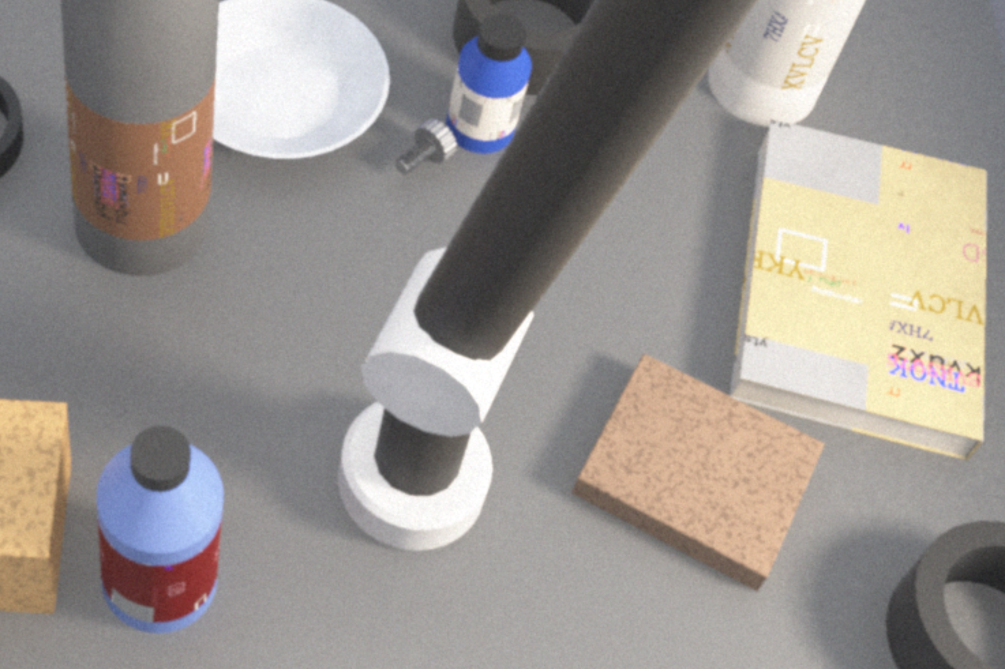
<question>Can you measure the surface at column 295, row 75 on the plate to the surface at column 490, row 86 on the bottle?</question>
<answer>5.9 in</answer>
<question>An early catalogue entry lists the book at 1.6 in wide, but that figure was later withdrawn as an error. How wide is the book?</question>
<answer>5.9 in</answer>
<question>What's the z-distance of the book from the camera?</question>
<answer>42.3 in</answer>
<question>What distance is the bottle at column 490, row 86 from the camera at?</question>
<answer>43.5 in</answer>
